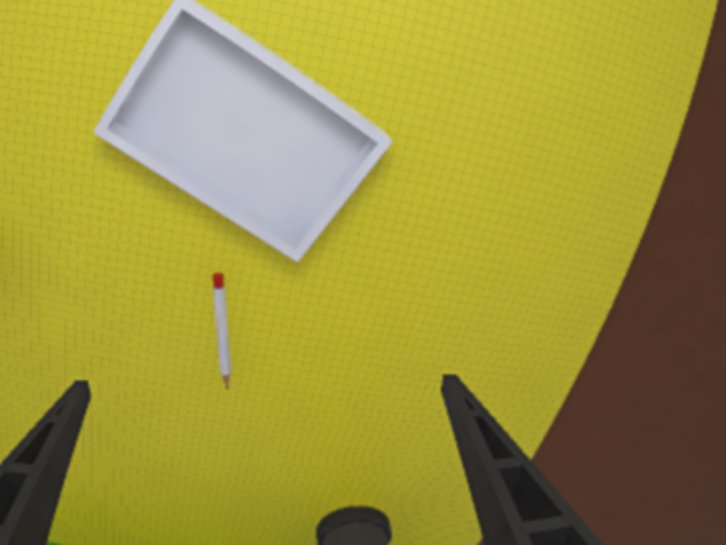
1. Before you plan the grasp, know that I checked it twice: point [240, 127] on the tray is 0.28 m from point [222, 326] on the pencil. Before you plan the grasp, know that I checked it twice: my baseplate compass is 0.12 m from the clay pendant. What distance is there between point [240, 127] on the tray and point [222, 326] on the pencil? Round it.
Straight line: 0.28 m.
